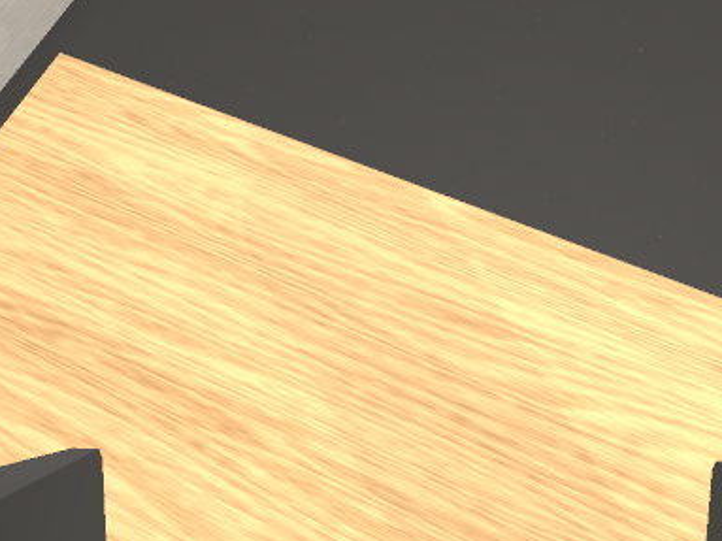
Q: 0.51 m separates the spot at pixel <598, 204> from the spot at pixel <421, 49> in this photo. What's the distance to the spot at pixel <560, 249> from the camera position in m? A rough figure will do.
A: around 0.49 m
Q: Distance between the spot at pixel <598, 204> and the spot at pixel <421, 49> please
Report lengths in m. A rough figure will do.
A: 0.51 m
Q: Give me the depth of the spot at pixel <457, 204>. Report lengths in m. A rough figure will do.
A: around 0.51 m
